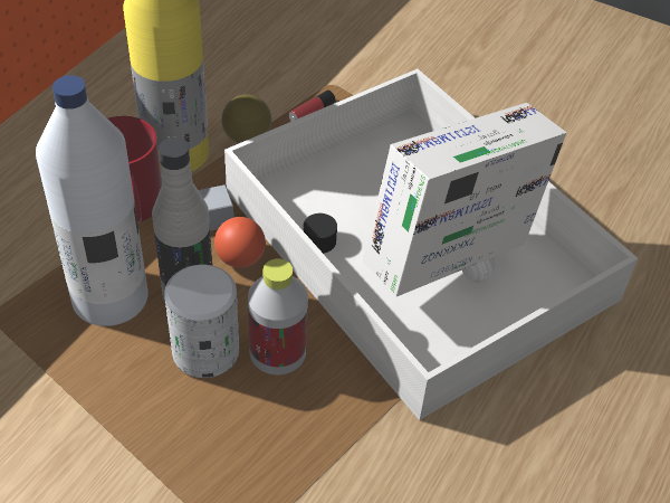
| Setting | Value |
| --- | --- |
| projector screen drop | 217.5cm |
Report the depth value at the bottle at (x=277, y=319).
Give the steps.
Real size ≈ 6.0 cm
Edge pixels: (248, 316), (306, 316)
Apparent size = 306 - 248 = 58 px
Focal length ≈ 990 px
Distance from the camera = focal length × real size / apparent size = 990 × 6.0 / 58 = 102.4 cm
